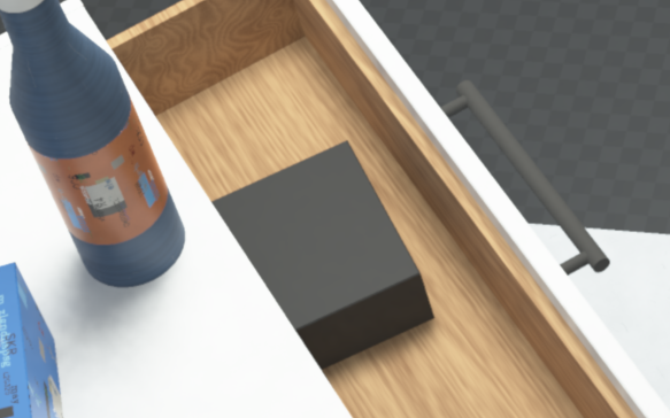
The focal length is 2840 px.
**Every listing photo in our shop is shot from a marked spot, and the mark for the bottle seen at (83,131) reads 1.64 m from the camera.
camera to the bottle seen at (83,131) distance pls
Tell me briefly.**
Depth: 1.64 m.

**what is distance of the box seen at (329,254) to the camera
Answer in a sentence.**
That's 1.82 m.

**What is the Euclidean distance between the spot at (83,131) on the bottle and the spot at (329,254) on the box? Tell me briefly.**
Straight line: 0.24 m.

